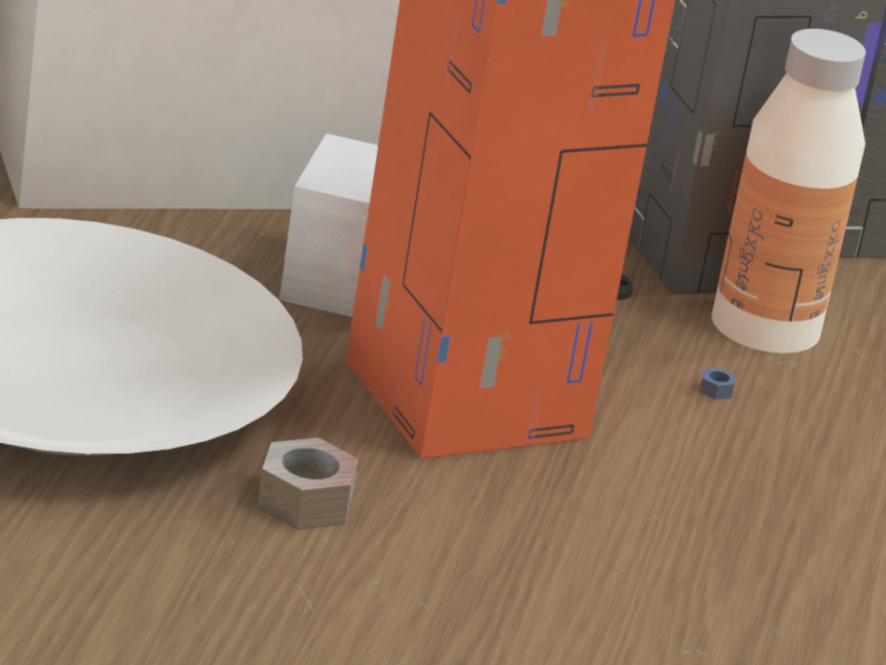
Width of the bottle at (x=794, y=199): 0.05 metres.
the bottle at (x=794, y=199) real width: 0.05 metres
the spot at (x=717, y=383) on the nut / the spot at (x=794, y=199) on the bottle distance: 0.09 metres
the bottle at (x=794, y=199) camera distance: 1.41 metres
